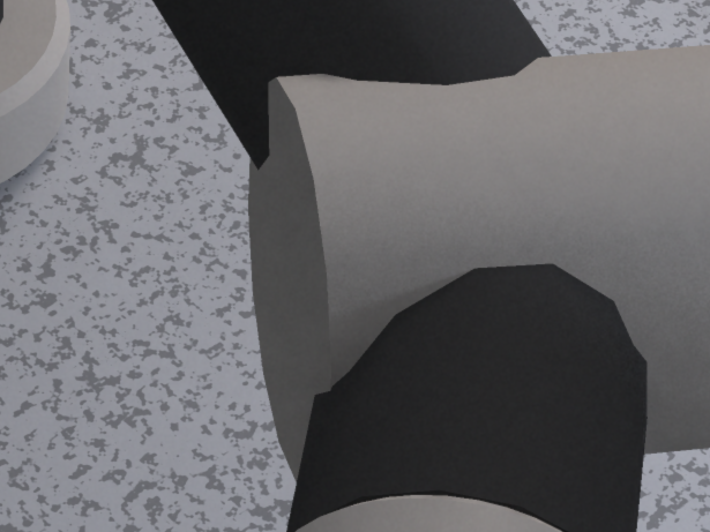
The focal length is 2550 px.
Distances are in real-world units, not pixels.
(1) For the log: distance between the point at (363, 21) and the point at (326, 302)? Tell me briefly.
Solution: I'd say 5.3 cm.
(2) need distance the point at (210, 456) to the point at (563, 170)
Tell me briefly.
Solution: That's roughly 27.5 cm.
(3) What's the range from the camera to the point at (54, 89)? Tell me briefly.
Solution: Approximately 71.1 cm.
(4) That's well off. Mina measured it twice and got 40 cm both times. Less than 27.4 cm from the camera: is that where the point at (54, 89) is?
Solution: no
